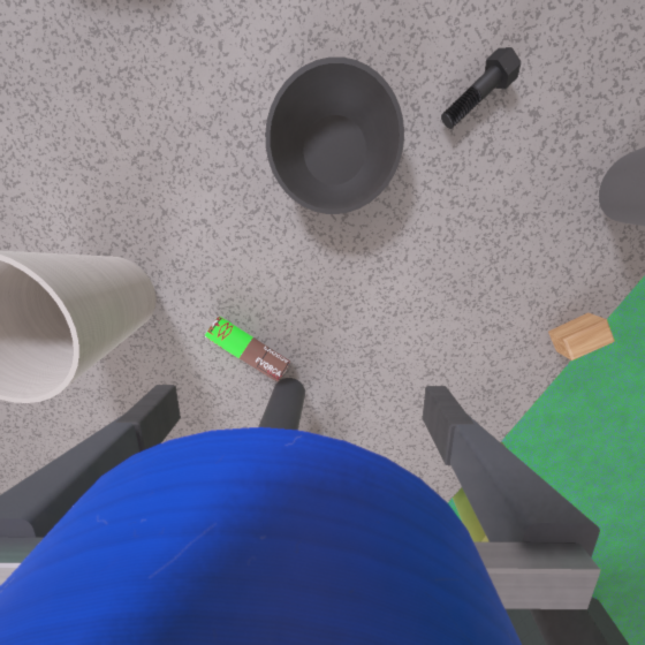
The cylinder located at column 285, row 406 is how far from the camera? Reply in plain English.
Approximately 236 mm.
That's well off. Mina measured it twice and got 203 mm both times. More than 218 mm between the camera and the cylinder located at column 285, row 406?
nope
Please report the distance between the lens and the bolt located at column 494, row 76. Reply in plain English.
That's 164 mm.
